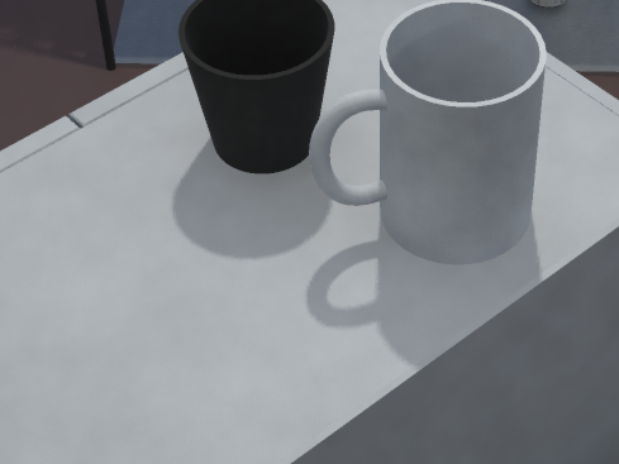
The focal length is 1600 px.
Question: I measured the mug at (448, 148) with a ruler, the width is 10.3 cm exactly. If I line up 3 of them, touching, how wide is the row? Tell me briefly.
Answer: Going by the figure you gave, it's 30.9 cm.

